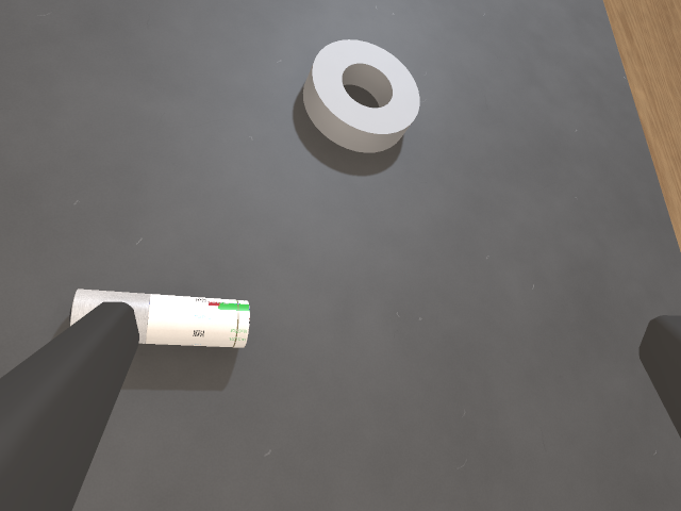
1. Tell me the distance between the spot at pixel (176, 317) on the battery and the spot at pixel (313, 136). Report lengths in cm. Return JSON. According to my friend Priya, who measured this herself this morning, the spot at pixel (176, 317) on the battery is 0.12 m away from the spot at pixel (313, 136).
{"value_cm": 12}
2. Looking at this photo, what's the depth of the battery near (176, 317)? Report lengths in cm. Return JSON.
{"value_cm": 19.2}
